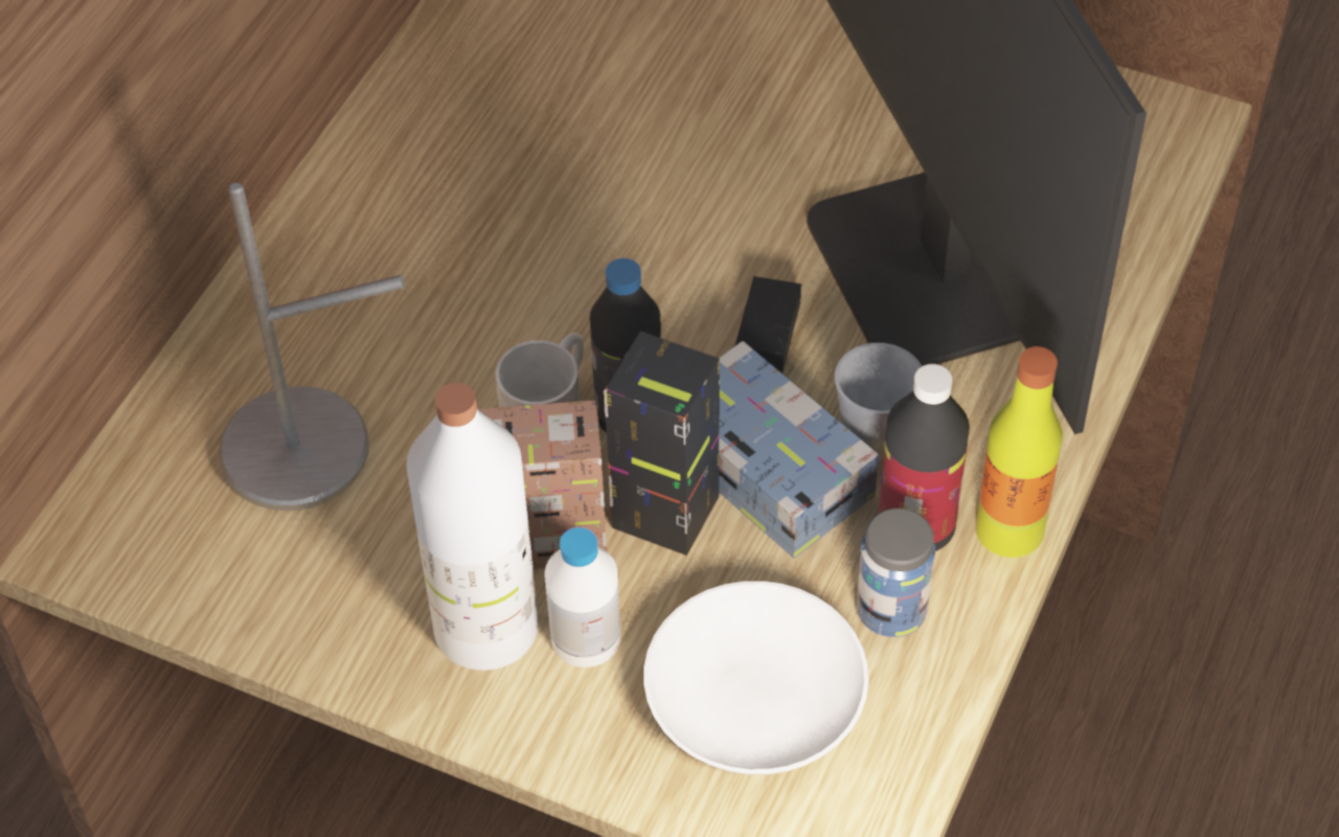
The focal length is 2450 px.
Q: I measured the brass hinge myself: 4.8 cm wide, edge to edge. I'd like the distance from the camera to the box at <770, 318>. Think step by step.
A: Actual size: about 4.7 cm
Edges: (743, 316), (793, 328)
Apparent size = sqrt((793 - 743)^2 + (328 - 316)^2) = 51 px
Depth = focal length * actual size / apparent size = 2450 * 4.7 / 51 = 225.8 cm
